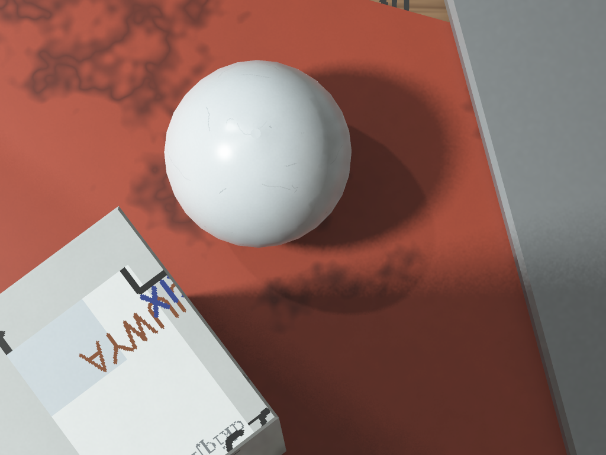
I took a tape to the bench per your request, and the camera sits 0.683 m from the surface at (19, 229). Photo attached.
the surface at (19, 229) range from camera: 0.683 m
